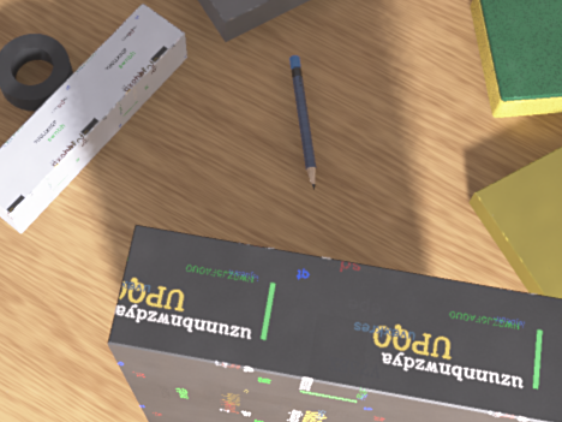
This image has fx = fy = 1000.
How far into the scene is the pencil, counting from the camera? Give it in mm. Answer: 748
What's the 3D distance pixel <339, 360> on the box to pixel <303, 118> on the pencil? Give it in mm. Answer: 364
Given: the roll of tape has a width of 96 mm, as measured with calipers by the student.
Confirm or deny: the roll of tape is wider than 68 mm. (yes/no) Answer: Yes.
